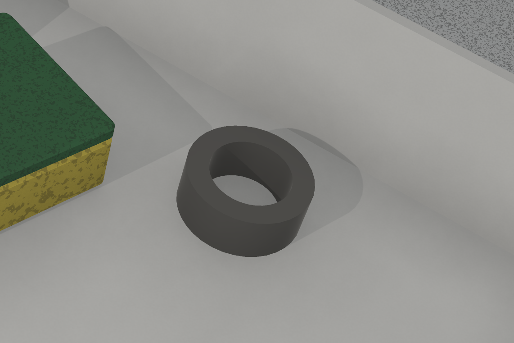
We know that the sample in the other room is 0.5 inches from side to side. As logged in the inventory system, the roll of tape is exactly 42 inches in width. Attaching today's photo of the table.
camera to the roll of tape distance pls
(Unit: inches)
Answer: 15 inches
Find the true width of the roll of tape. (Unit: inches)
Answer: About 1.9 inches, going by the photo. Is 42 inches a typo?
